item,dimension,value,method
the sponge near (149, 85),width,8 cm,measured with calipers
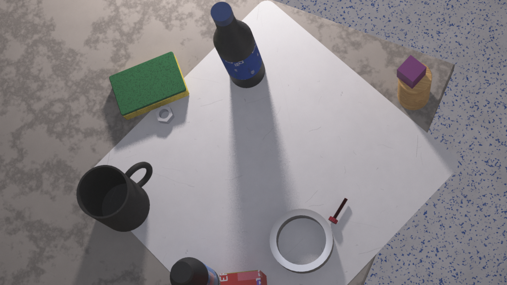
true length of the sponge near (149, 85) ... 11.7 cm
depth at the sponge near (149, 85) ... 136.1 cm
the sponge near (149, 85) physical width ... 8 cm
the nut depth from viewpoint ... 136.7 cm
